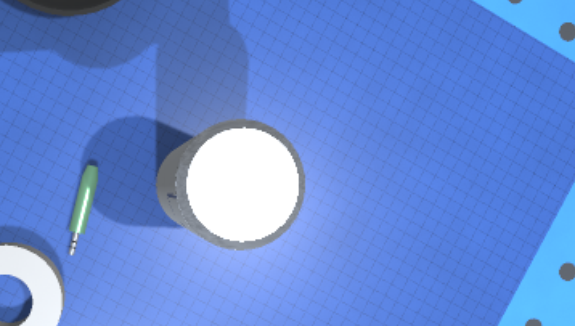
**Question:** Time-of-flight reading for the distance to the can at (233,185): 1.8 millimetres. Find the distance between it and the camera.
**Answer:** That 1.8 millimetres doesn't fit this picture. I'd estimate 245 millimetres.

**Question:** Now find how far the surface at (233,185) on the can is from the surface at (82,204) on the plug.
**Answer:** Somewhere around 141 millimetres.

